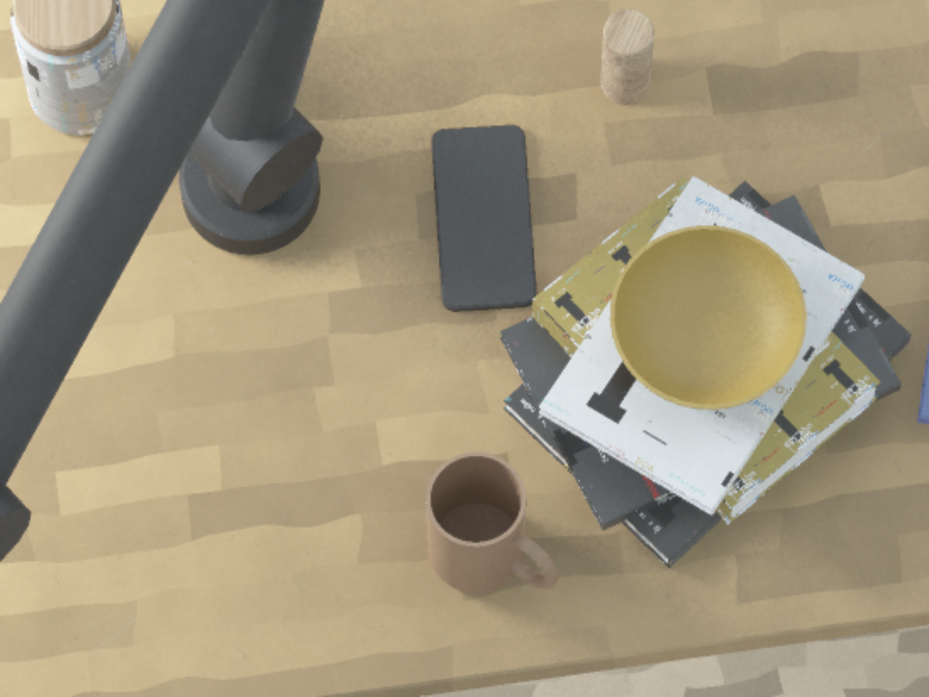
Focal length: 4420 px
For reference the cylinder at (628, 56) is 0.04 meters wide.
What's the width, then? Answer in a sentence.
It's 0.04 meters.
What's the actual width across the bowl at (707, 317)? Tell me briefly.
0.15 meters wide.
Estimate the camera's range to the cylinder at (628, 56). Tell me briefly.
3.58 meters from the camera.
